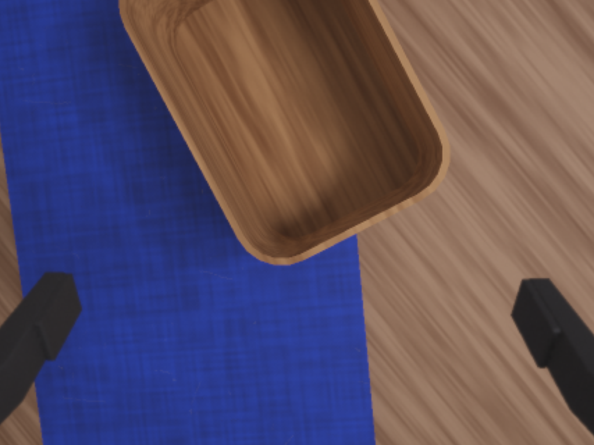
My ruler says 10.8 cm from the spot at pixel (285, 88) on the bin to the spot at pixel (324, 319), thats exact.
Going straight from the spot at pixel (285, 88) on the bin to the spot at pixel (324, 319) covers 10.8 cm.
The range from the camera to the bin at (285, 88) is 22.3 cm.
